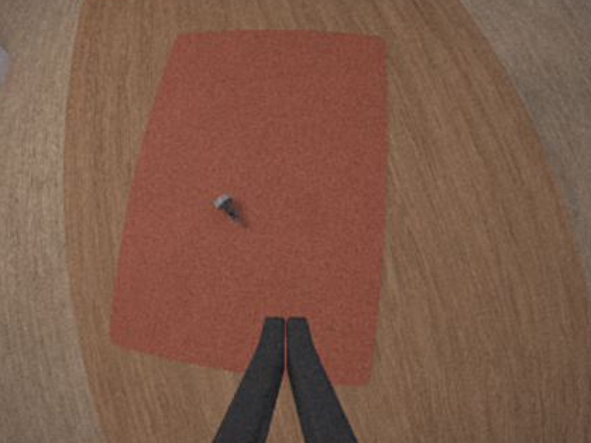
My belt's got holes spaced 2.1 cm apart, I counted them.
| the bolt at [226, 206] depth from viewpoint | 43.5 cm |
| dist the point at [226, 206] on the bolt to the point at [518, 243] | 41.1 cm |
